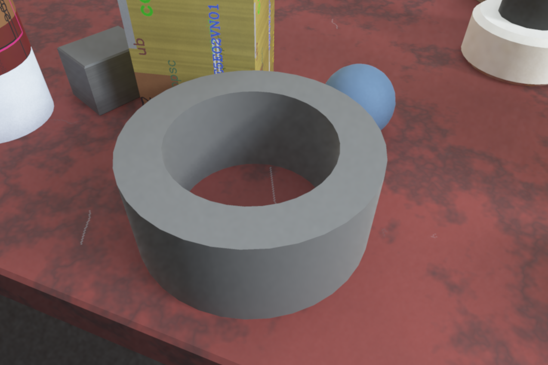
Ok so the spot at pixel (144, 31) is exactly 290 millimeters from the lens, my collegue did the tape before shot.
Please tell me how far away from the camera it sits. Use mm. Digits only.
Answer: 290
